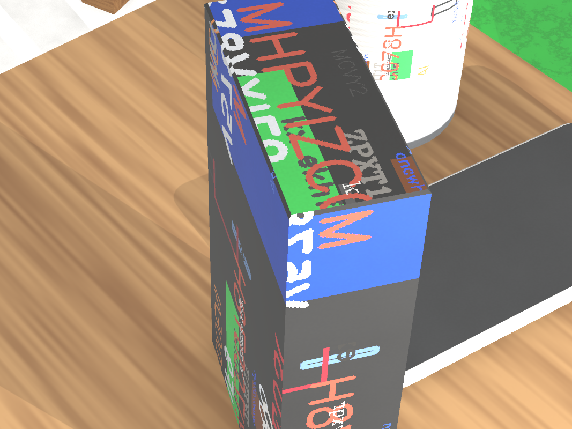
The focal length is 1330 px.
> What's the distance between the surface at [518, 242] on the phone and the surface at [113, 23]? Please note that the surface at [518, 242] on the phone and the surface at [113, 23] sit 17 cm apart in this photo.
17 cm
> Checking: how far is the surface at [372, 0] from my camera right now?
38.6 cm
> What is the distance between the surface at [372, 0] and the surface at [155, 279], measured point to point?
10.3 cm
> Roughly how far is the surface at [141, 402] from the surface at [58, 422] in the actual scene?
2.2 cm
